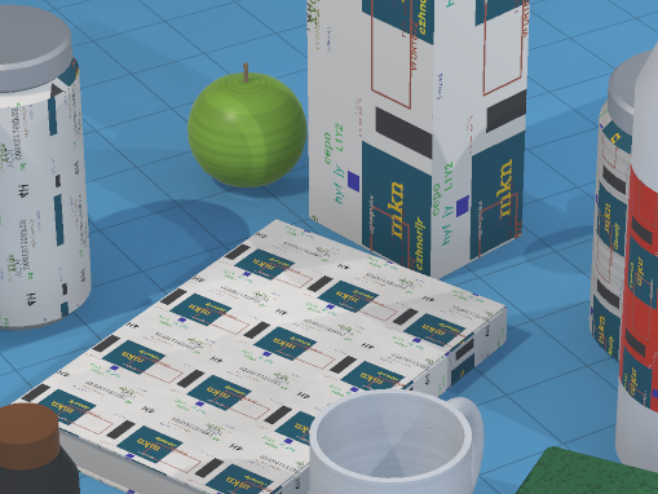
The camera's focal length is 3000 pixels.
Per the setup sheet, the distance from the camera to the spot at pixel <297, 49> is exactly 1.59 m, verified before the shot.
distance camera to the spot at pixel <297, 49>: 1.59 m
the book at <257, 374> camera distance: 1.29 m
